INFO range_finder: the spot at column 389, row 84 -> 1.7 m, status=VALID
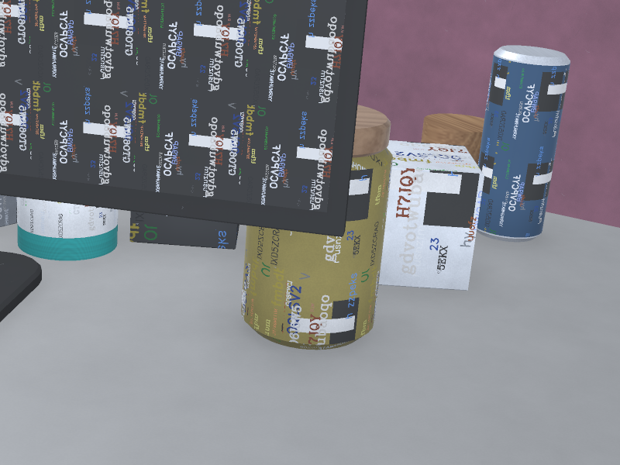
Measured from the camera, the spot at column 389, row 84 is 1.7 m away.
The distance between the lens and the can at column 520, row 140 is 0.98 m.
